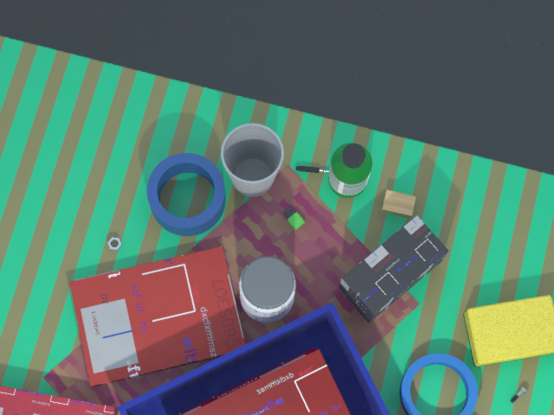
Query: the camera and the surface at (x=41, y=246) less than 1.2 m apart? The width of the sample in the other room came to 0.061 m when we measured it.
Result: No.
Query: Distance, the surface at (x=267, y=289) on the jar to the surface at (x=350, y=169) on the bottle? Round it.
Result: Approximately 0.2 m.
